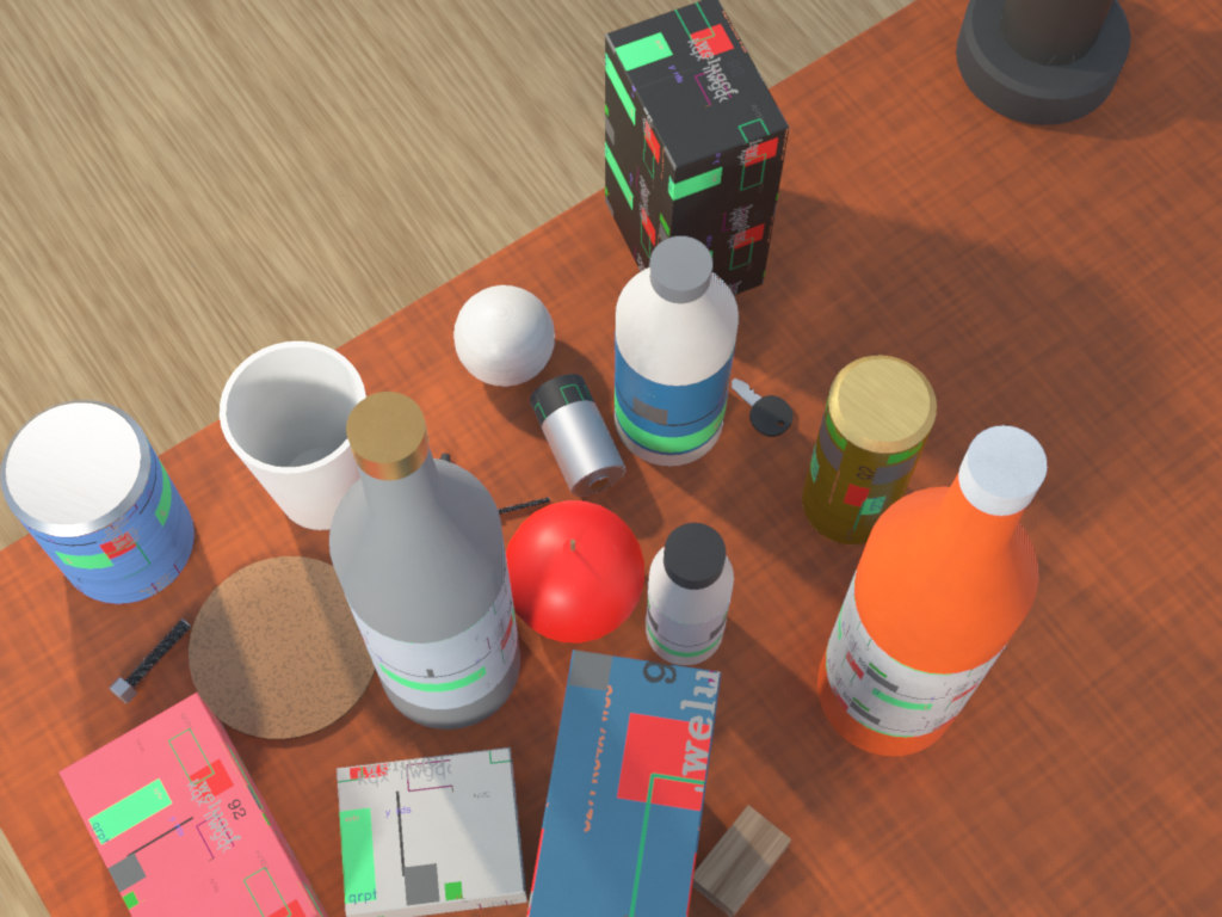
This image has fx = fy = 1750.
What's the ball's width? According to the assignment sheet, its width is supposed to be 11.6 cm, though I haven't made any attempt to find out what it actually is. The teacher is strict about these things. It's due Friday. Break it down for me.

Distance ≈ 97.3 cm
Opposite edges: (454, 335), (554, 335)
Apparent span = 554 - 454 = 100 px
Real span = distance × apparent span / focal length = 97.3 × 100 / 1750 = 5.6 cm
